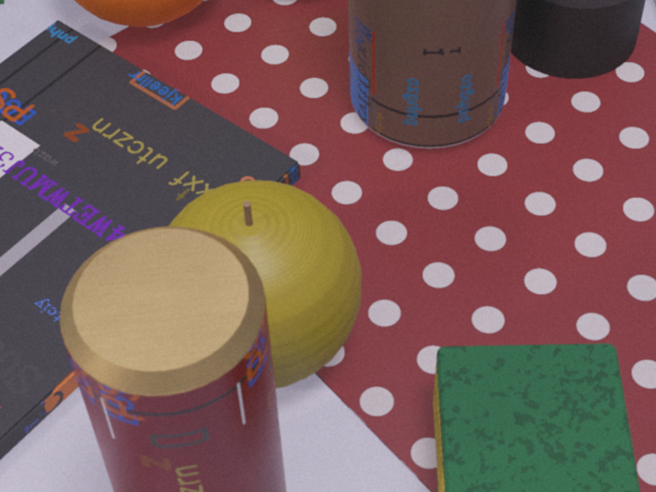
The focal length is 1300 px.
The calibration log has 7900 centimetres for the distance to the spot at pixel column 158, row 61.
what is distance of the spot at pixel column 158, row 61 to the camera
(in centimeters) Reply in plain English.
It looks closer to 57.8 centimetres, so I'd double-check that 7900 centimetres.
